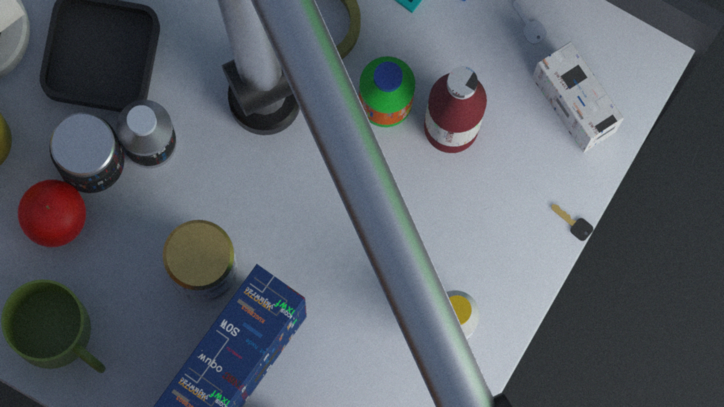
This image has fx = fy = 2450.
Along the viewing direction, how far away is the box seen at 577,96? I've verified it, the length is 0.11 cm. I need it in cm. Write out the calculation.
0.11 cm can't be right, so I'll go by the picture.
Real span ≈ 10.7 cm
Edge pixels: (549, 55), (605, 138)
Span in the image = √((605 - 549)² + (138 - 55)²) = 100 px
Distance = focal length · real span / span in the image = 2450 · 10.7 / 100 = 262.1 cm
